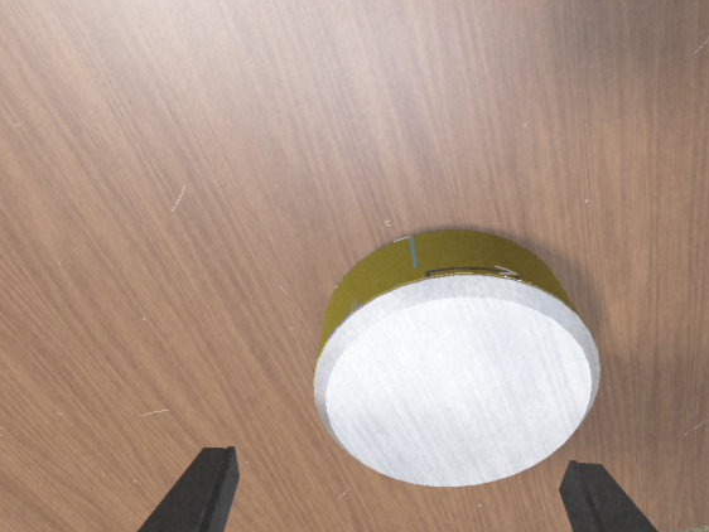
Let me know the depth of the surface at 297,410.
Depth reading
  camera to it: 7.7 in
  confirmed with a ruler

7.7 in.

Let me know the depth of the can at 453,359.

Around 5.2 in.

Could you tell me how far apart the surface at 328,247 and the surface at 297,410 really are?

Around 3.1 in.

